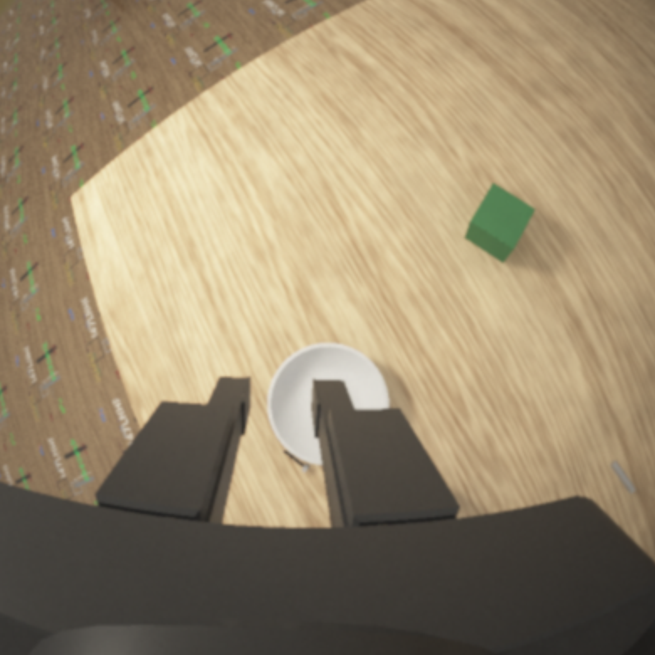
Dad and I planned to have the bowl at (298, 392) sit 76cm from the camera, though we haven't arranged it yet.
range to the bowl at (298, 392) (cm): 38.4
